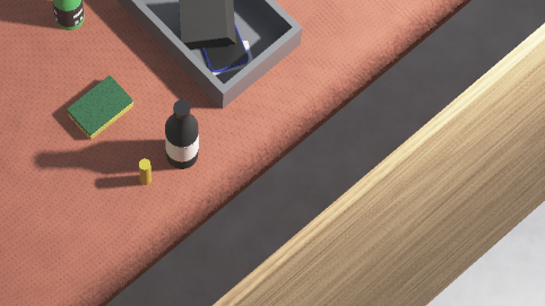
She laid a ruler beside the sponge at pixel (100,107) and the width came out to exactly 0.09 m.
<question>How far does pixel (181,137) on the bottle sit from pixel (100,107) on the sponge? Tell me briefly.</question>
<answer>I get 0.27 m.</answer>
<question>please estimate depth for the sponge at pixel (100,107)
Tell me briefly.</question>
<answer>Depth: 4.31 m.</answer>
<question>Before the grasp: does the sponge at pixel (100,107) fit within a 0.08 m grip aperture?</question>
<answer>no</answer>
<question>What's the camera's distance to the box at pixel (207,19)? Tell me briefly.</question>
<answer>The depth is 4.33 m.</answer>
